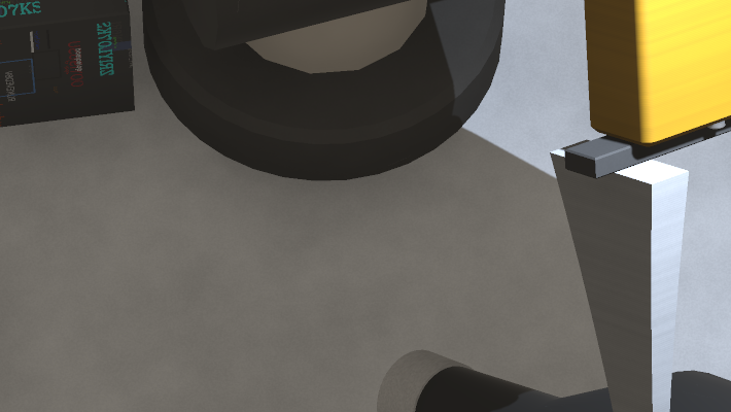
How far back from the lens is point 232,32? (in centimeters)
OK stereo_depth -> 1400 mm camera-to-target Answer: 140 cm
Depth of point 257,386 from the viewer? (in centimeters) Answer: about 143.4 cm
